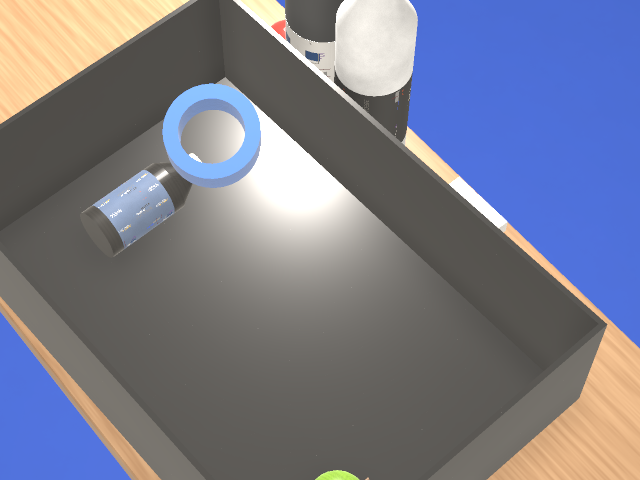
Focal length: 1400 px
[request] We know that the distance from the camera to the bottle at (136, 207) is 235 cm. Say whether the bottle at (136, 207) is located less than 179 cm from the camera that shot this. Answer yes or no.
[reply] No
